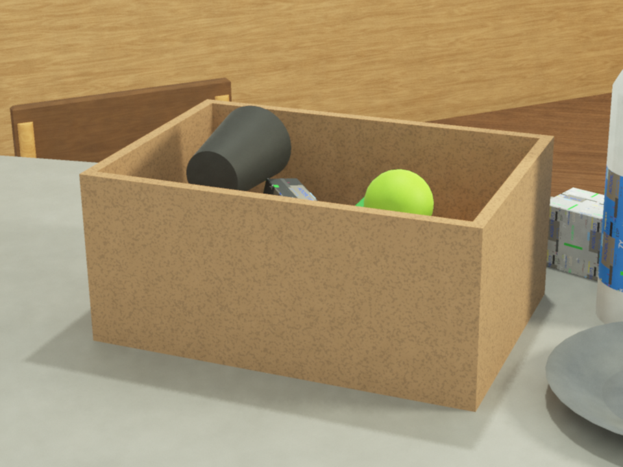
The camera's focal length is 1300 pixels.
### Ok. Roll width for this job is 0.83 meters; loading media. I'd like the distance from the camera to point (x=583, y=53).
Approx. 5.29 meters.

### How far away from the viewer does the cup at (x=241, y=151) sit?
Approx. 1.233 meters.

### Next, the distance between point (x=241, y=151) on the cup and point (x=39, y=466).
Approx. 0.359 meters.

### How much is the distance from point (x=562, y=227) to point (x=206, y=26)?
Approx. 3.321 meters.

